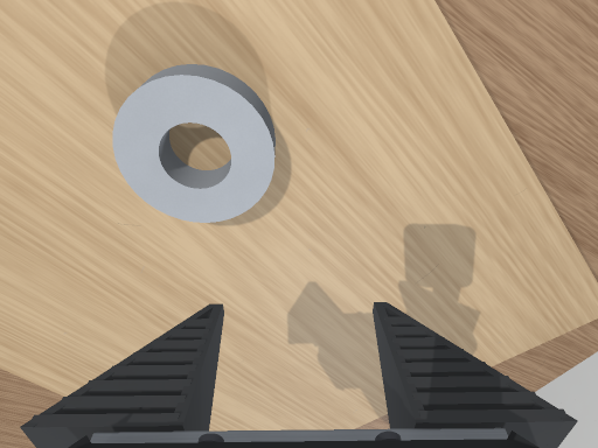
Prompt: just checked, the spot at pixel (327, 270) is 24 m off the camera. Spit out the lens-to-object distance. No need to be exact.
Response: It looks closer to 24 cm, so I'd double-check that 24 m.

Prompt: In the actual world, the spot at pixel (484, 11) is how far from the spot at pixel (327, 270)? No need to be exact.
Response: 15 cm

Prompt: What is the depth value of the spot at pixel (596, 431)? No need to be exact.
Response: 43 cm

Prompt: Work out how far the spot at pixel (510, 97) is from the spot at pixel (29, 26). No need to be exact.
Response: 21 cm

